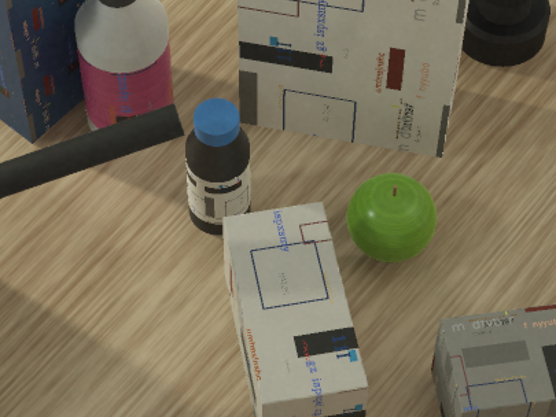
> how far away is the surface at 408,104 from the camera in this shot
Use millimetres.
~1218 millimetres
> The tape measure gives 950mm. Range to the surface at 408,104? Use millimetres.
950 millimetres
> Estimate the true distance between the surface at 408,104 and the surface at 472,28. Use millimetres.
~82 millimetres
